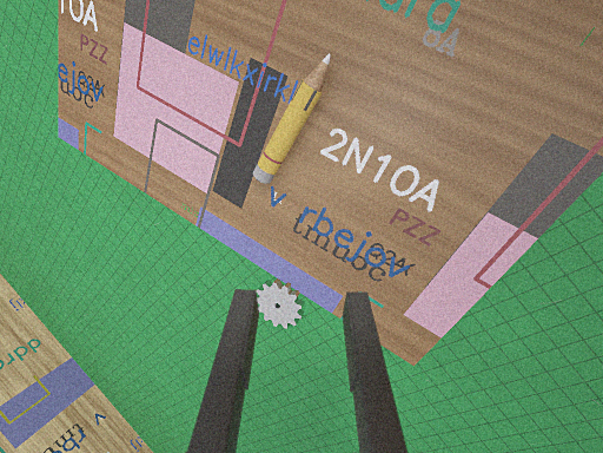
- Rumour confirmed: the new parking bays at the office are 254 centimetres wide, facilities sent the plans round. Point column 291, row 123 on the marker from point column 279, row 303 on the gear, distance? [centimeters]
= 15.9
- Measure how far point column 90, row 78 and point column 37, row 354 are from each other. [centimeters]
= 44.6
